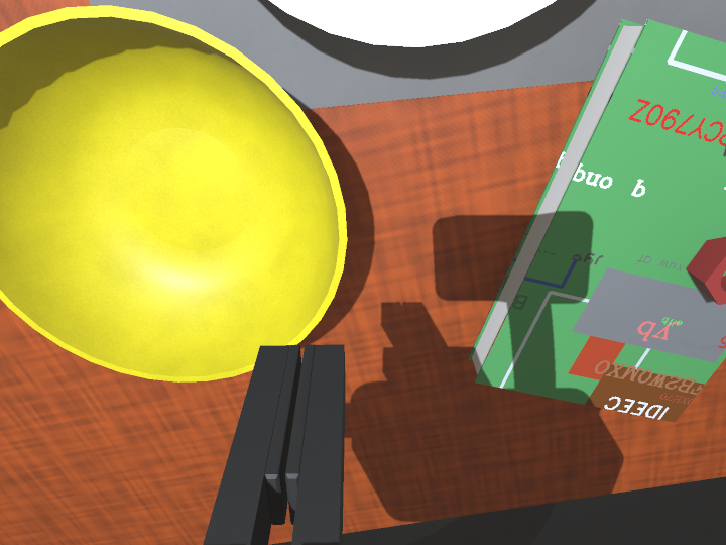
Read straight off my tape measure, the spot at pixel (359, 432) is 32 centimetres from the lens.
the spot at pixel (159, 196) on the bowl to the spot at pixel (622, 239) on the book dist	23 centimetres.
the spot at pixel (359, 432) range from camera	32 centimetres.
